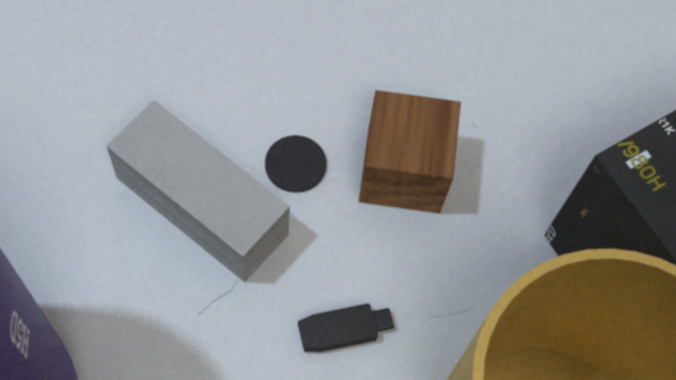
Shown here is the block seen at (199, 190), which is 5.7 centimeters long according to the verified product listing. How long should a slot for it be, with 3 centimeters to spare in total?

8.7 centimeters

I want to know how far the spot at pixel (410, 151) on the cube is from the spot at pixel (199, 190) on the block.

6.2 centimeters

